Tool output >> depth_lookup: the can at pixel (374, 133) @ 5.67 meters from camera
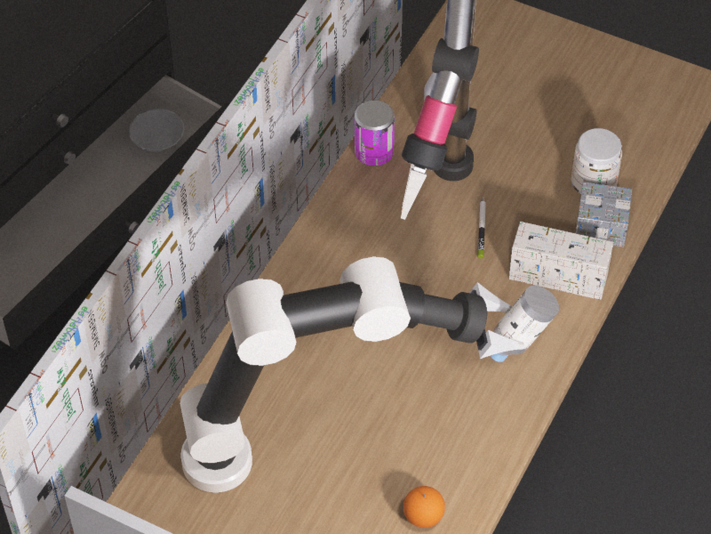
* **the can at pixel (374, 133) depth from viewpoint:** 5.67 meters.
